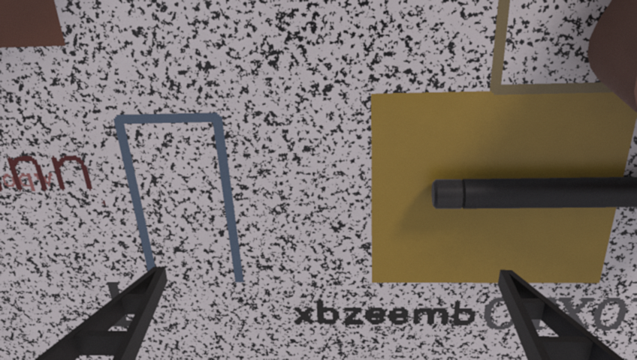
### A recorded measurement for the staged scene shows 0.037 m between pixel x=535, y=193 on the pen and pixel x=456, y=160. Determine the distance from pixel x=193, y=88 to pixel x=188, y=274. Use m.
0.104 m

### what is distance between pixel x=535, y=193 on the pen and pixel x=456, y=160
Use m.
0.037 m

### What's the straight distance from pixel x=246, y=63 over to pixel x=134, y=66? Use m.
0.05 m

